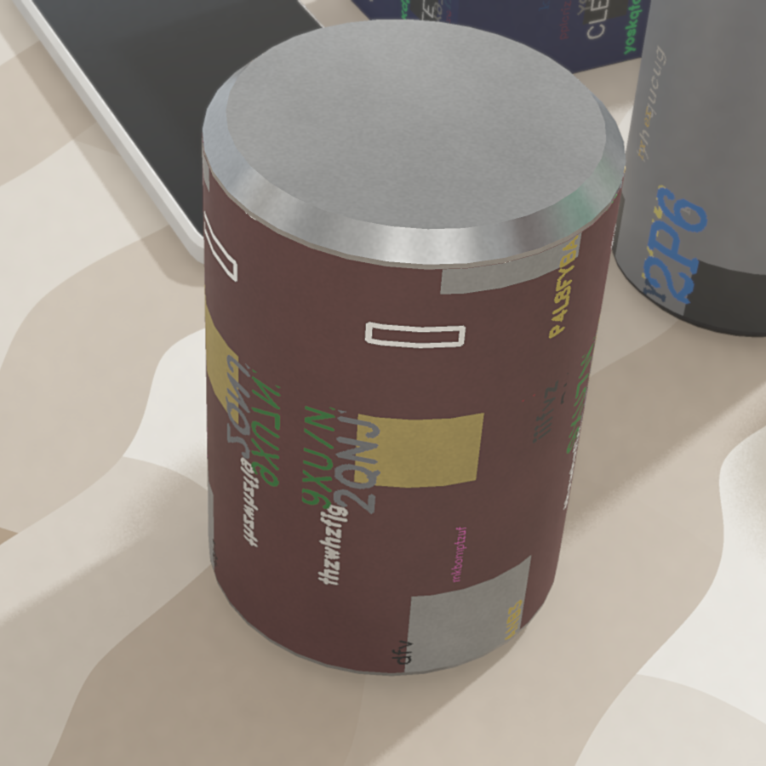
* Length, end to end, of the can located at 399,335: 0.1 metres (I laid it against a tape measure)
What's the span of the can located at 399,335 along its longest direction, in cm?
10 cm
